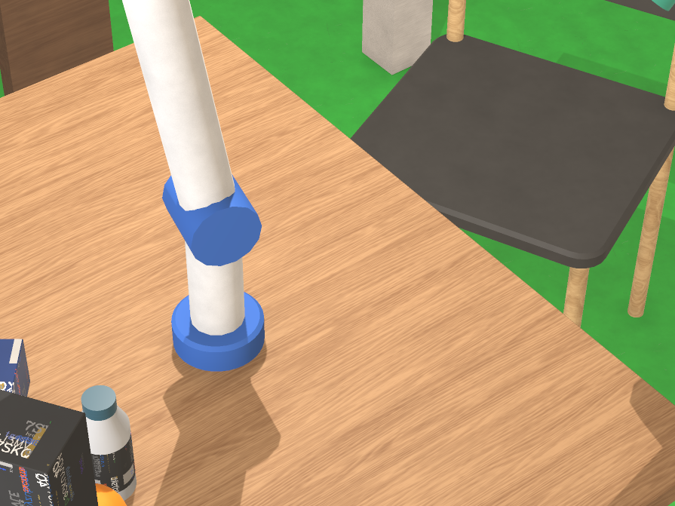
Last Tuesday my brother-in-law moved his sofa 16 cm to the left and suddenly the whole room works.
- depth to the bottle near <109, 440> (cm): 145
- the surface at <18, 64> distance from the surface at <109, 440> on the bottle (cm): 144
